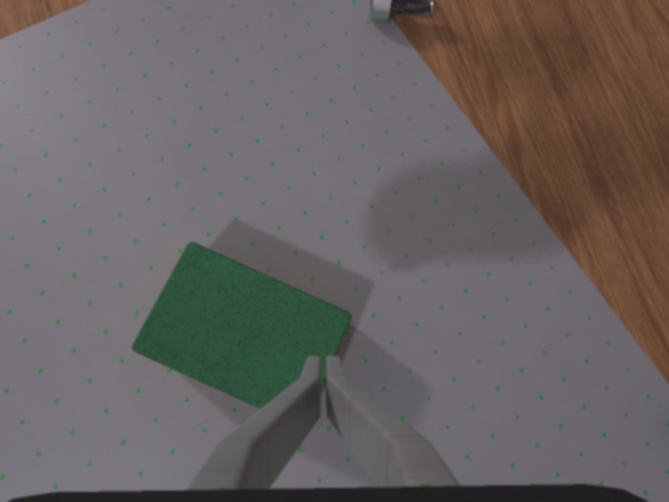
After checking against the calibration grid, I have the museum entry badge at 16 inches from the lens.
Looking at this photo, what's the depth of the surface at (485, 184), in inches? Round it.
11

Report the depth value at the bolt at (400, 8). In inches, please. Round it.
12

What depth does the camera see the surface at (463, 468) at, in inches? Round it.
10

